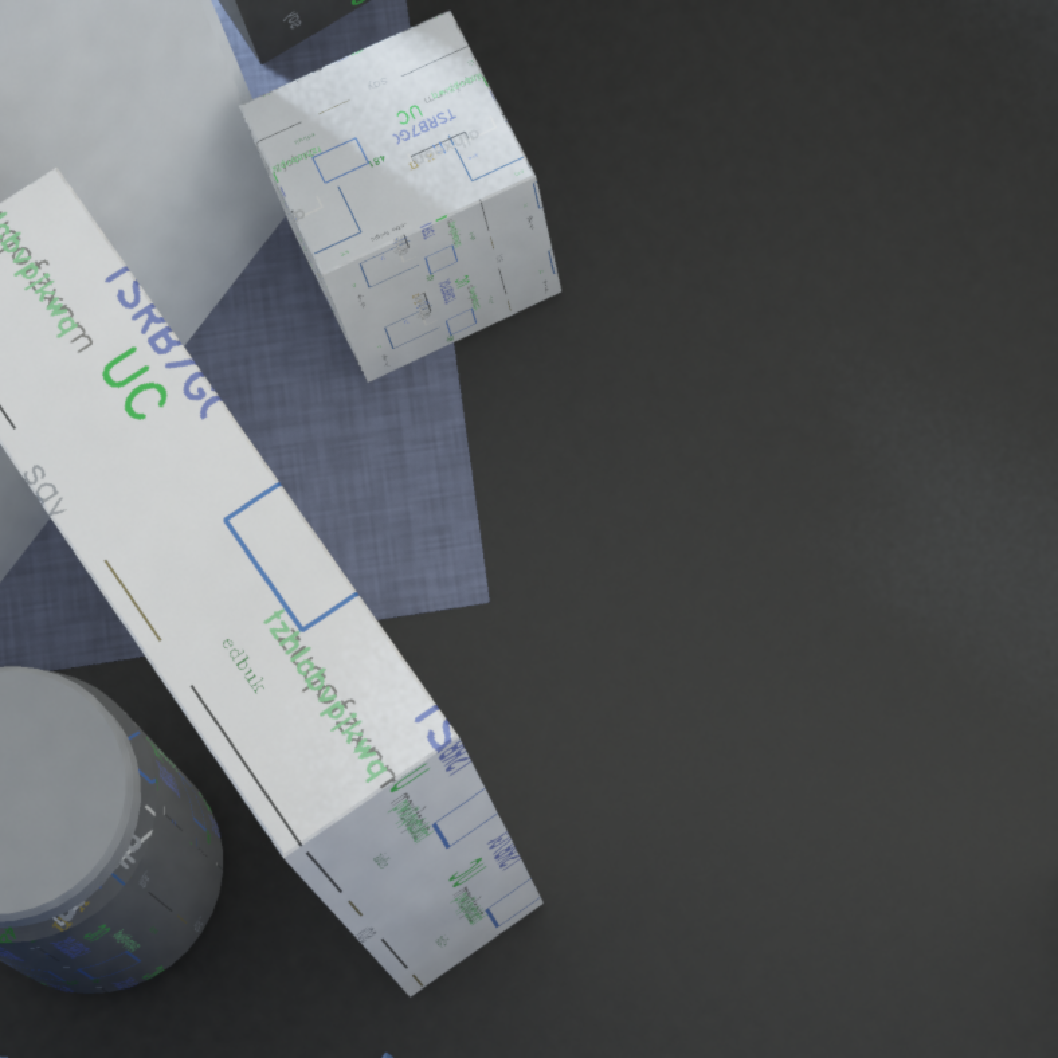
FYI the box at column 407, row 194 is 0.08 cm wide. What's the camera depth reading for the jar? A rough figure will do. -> Roughly 0.98 metres
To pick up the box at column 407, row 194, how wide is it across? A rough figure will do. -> Roughly 0.08 metres. The 0.08 cm figure must have the wrong number or unit.
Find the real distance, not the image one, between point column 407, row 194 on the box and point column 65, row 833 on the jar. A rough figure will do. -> Roughly 0.24 metres
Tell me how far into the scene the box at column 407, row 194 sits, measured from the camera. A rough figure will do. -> Roughly 1.07 metres
